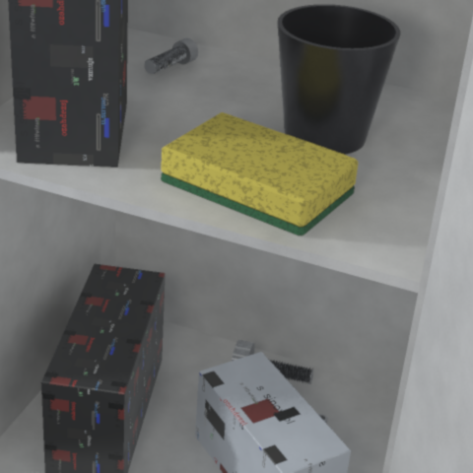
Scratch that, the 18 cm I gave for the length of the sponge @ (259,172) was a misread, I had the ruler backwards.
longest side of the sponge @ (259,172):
11.4 cm
